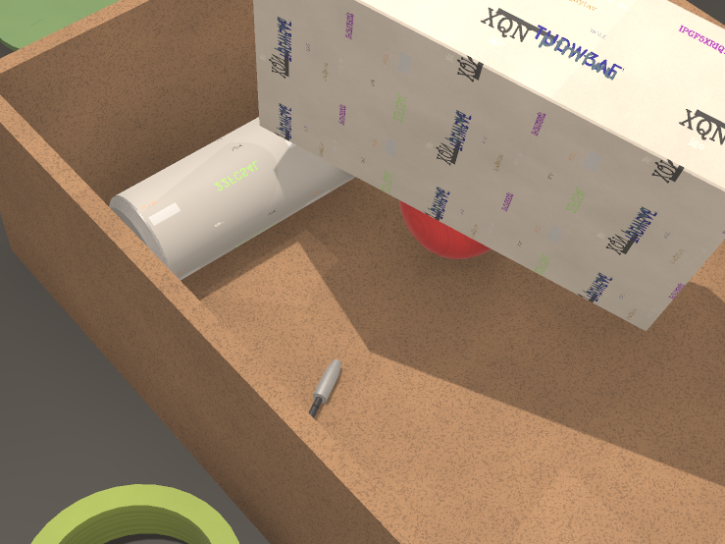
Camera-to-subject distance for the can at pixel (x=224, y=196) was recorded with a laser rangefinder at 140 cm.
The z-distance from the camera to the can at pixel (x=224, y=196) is 140 cm.
